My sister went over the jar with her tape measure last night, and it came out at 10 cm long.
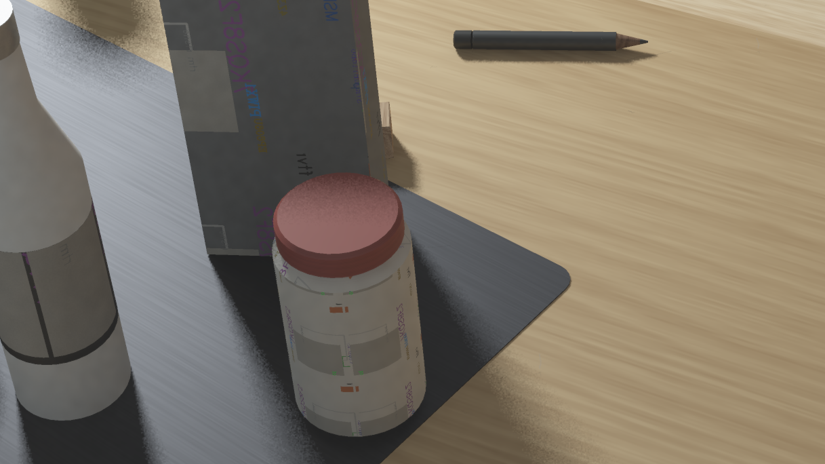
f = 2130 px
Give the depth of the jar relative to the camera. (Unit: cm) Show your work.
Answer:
True span: about 10.0 cm, as given
Endpoints: (332, 173), (365, 435)
Span in the image = sqrt((365 - 332)^2 + (435 - 173)^2) = 264 px
Distance = focal length * true span / span in the image = 2130 * 10.0 / 264 = 80.7 cm
